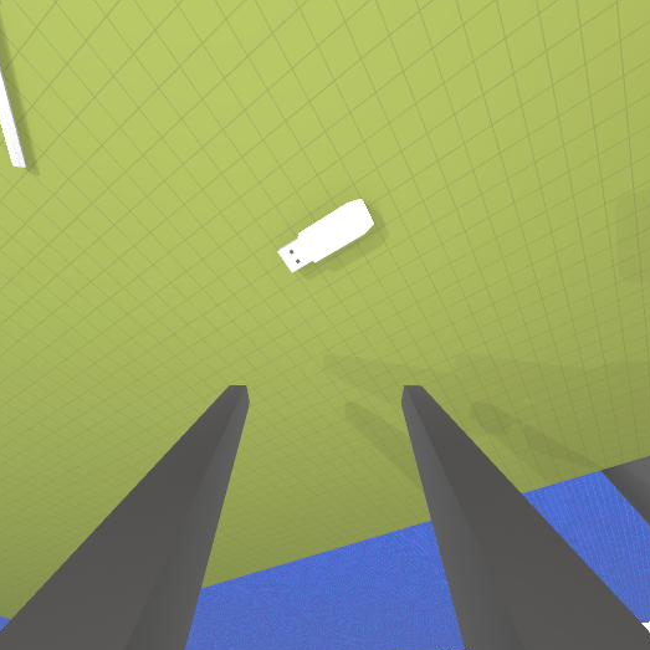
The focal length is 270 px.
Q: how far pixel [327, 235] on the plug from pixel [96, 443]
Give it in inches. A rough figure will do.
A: approximately 9 inches
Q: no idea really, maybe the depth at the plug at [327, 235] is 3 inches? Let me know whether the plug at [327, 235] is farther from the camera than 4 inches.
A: yes
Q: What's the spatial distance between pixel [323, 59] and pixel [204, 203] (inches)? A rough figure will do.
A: approximately 3 inches
